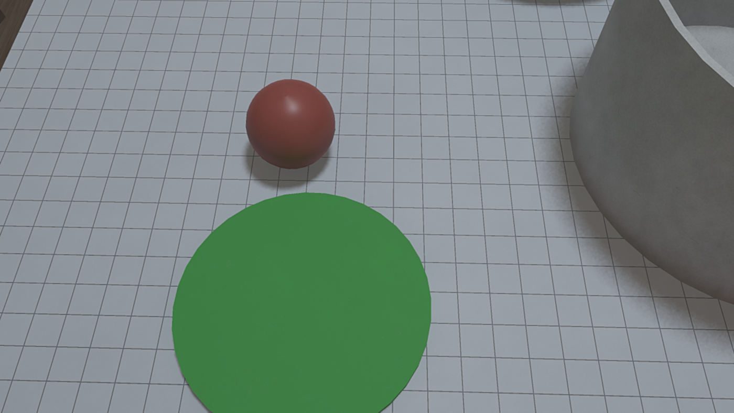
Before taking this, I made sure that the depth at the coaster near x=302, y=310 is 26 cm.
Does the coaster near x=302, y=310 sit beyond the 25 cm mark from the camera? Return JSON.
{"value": true}

